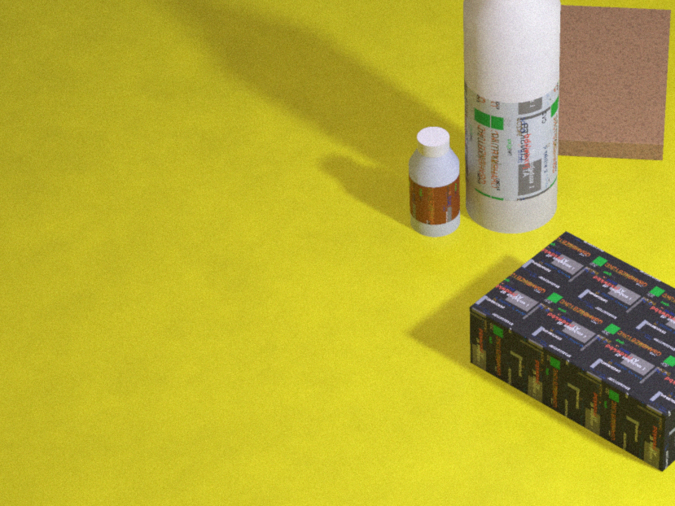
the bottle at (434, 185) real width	0.05 meters
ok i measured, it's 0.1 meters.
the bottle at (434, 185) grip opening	0.1 meters
